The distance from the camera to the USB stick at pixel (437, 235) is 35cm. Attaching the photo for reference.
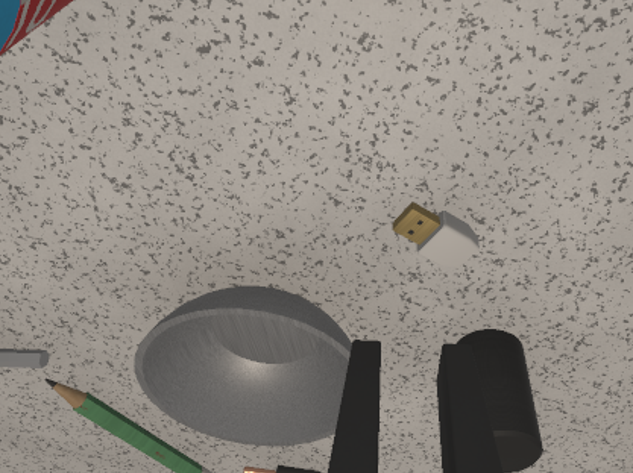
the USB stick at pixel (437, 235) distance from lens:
35cm
